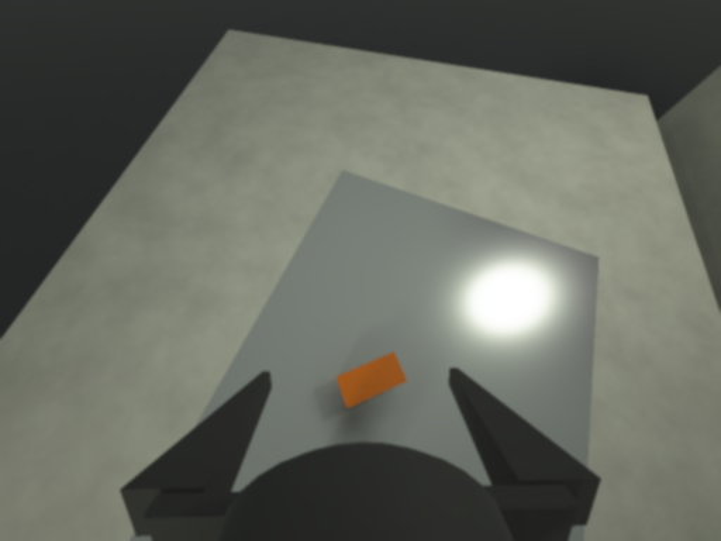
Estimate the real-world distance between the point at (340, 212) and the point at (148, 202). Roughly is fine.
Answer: About 29cm.
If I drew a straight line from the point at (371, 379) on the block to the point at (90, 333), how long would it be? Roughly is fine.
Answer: About 34cm.
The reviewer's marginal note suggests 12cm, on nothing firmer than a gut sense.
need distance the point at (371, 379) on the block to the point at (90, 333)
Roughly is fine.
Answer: About 34cm.
